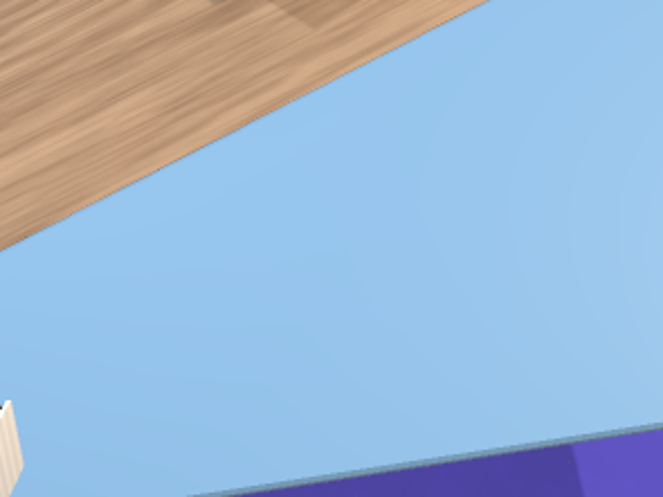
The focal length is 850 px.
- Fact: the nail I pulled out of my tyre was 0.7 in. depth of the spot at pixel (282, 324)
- approx. 14.2 in
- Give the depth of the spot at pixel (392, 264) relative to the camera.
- approx. 14.4 in
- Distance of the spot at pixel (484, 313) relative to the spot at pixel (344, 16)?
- approx. 6.1 in
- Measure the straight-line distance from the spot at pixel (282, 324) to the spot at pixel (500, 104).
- approx. 5.5 in
